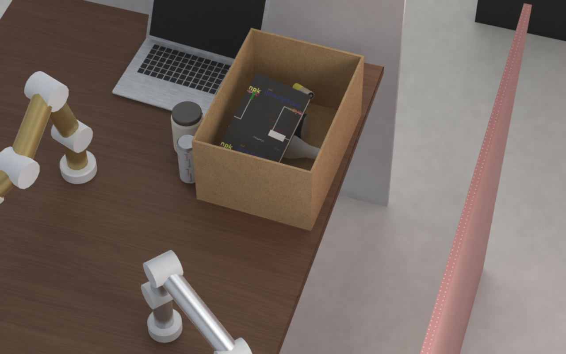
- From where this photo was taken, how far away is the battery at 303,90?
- Around 337 cm.
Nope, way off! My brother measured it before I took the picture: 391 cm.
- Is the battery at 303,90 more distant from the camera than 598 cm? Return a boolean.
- False
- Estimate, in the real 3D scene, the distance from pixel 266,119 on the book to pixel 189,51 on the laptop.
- It comes to 53 cm.
